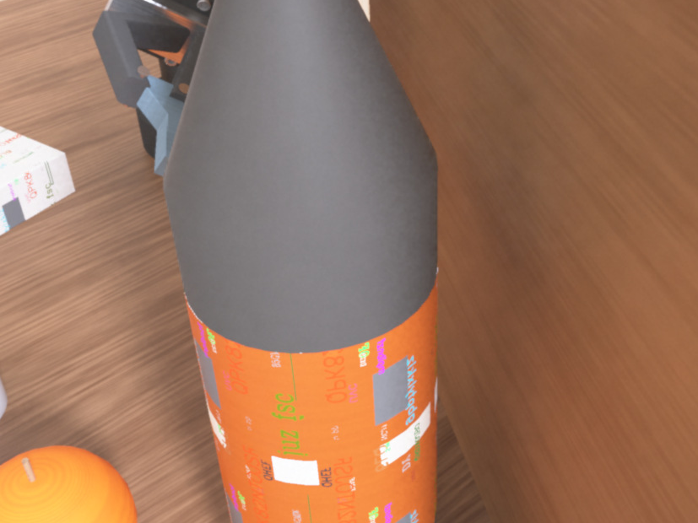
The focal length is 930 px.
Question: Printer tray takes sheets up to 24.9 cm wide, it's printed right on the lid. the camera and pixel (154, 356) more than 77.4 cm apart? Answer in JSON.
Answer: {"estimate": false}

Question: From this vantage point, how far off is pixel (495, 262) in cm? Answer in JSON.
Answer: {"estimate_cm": 31.6}

